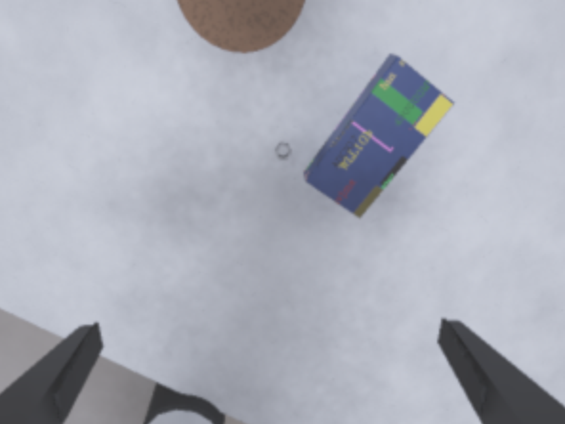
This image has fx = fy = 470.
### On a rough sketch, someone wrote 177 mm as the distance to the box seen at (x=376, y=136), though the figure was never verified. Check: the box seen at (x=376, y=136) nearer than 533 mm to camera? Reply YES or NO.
YES.

